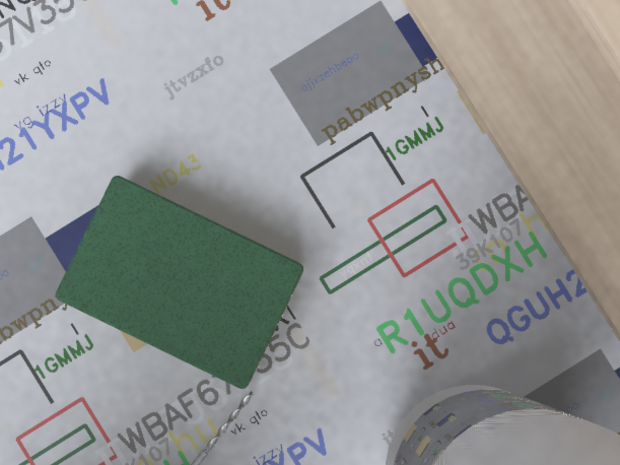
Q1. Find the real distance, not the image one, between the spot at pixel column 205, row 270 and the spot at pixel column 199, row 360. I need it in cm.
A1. 3.7

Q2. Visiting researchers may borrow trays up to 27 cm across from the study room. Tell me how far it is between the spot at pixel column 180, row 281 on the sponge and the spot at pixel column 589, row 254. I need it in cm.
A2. 17.3

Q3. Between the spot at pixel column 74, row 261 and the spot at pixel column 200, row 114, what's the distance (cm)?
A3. 8.8

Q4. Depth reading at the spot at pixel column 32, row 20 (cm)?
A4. 60.8

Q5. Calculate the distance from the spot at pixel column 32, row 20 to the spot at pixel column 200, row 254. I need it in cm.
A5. 13.2

